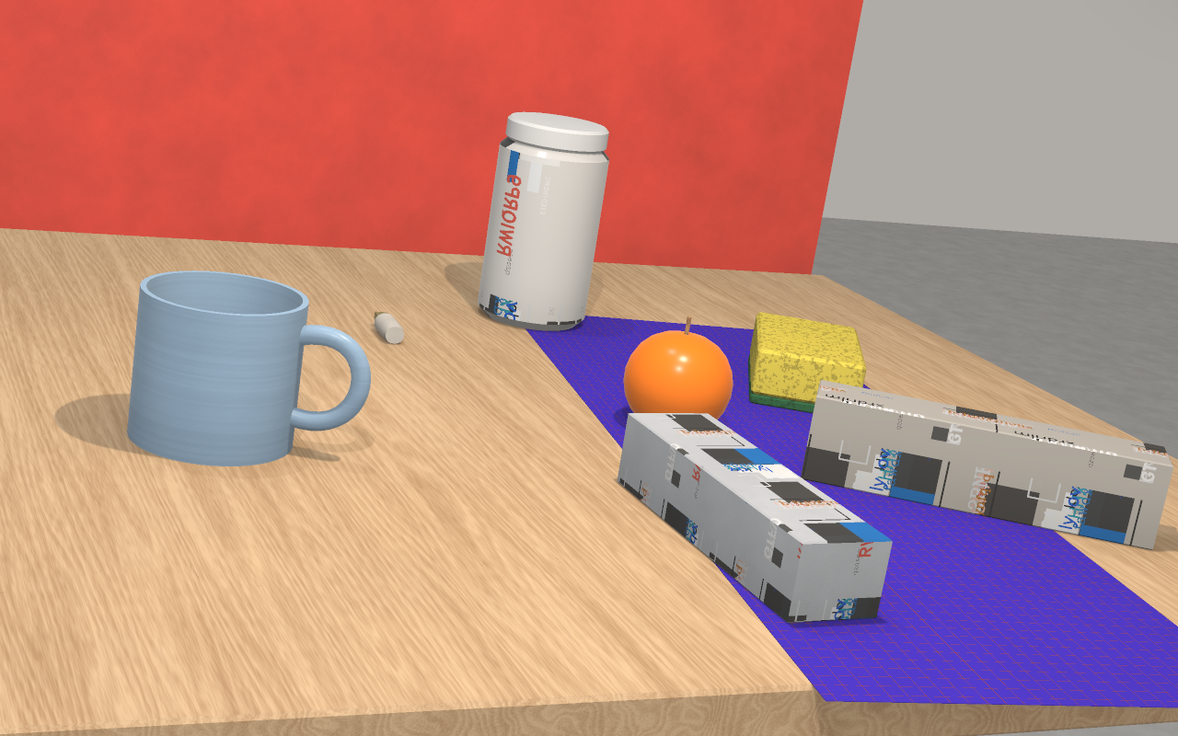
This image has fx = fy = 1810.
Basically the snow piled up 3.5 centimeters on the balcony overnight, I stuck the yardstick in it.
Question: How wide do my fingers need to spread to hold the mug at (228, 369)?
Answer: ~11.5 centimeters

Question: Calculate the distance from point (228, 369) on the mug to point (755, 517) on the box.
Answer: ~26.2 centimeters

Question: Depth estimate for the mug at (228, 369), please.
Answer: ~87.1 centimeters

